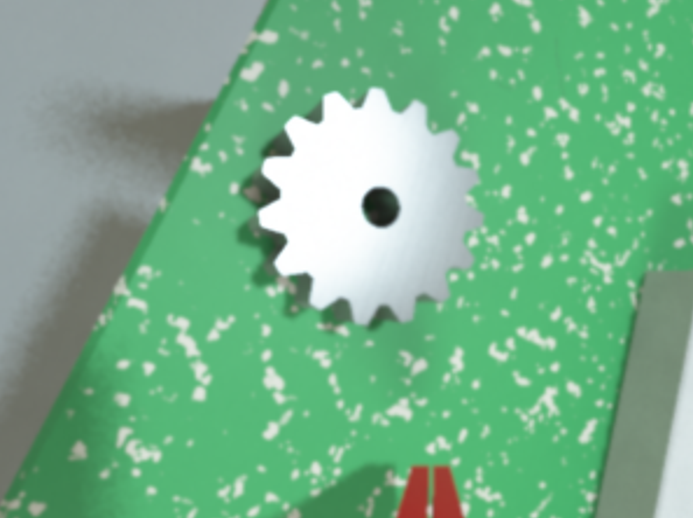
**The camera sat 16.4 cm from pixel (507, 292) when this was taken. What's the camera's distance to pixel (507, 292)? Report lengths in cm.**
16.4 cm.

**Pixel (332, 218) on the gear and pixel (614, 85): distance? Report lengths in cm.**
10 cm.

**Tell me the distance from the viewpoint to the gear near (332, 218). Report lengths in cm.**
13.5 cm.

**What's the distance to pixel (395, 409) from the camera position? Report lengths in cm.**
15.4 cm.

